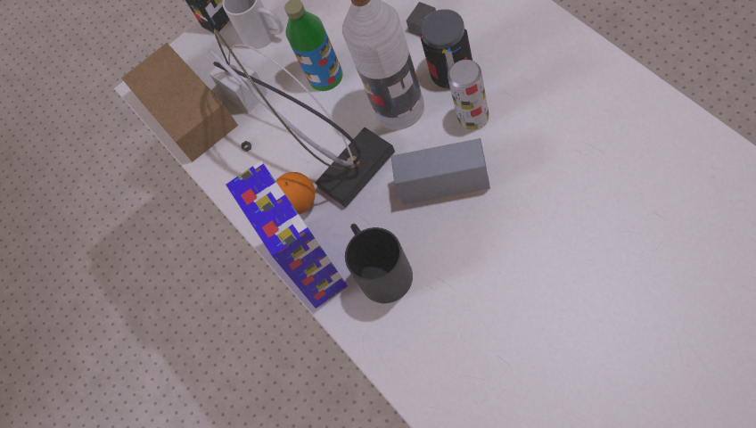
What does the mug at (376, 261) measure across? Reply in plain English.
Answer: I'd estimate 0.3 ft.
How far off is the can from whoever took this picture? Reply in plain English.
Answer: Its depth is about 4.4 ft.
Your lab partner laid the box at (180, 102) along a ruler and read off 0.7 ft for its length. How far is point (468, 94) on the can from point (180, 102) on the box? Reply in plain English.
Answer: 1.7 ft
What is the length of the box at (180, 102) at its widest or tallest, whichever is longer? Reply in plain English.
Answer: You said it's 0.7 ft.
